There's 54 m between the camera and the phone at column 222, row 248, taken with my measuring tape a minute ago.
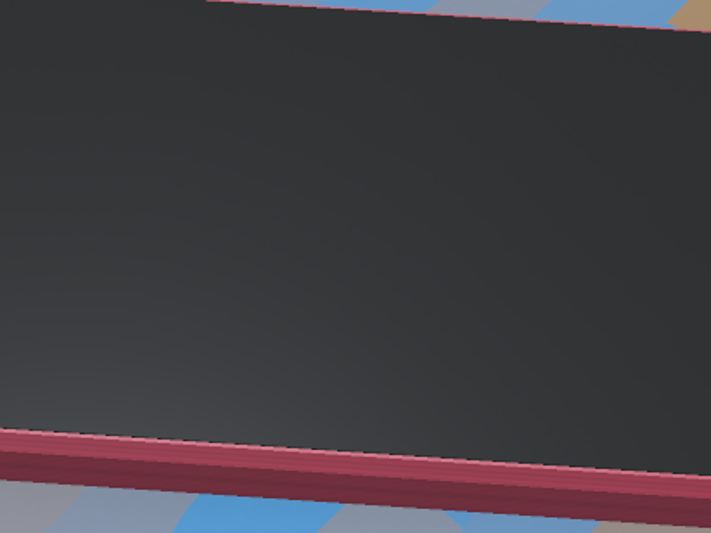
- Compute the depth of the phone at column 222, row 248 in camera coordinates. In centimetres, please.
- 54 m can't be right. It looks like about 54 centimeters.
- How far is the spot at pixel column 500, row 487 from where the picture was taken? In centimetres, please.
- approx. 51.9 centimeters
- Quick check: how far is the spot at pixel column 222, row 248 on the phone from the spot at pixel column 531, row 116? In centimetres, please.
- approx. 4.3 centimeters
